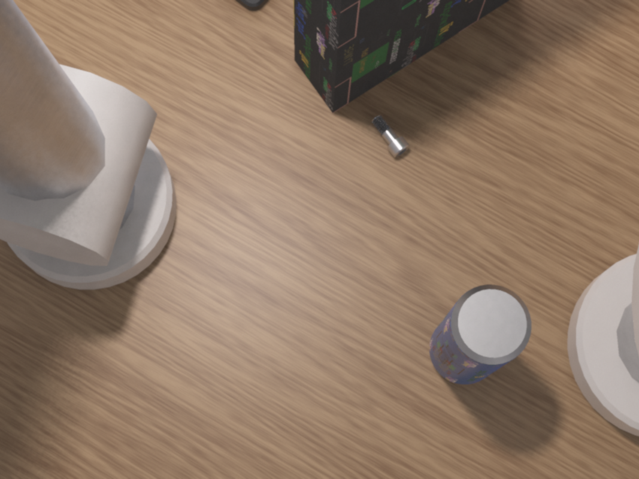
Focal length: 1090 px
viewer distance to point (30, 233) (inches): 28
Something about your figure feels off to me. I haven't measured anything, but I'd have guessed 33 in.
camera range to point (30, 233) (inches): 28
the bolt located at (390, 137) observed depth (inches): 34
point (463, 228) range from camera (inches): 34
